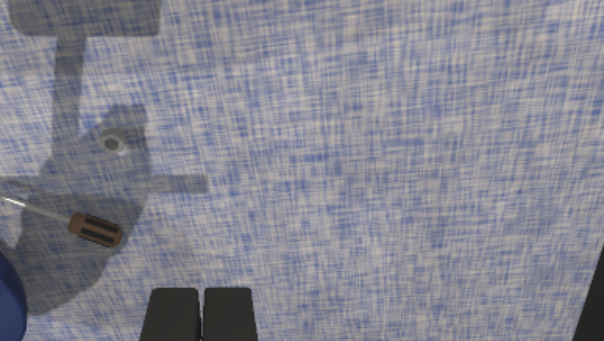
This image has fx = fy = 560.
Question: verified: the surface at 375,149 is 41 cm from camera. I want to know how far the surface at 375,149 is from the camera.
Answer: 41 cm

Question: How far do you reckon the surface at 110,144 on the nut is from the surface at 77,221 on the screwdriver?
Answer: 7.6 cm

